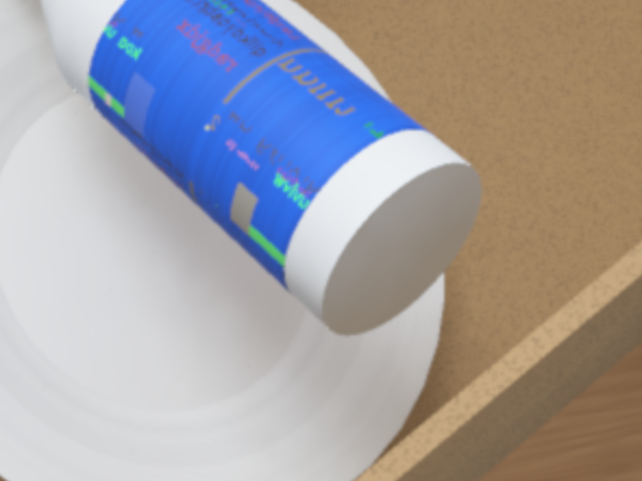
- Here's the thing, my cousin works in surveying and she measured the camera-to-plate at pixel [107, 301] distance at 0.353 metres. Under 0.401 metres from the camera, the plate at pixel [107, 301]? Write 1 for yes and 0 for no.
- 1
